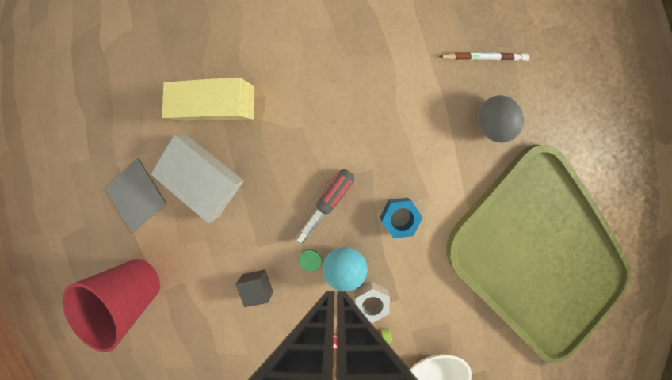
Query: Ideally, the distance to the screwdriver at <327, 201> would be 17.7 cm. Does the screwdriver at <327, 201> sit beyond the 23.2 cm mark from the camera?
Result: Yes
